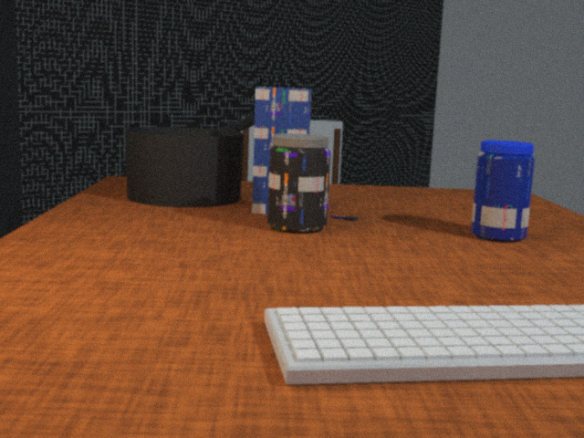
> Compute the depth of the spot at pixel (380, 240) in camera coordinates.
Approximately 960 mm.
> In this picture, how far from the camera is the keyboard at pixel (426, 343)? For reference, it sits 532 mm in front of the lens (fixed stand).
The camera is 532 mm from the keyboard at pixel (426, 343).
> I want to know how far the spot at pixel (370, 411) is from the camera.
456 mm.
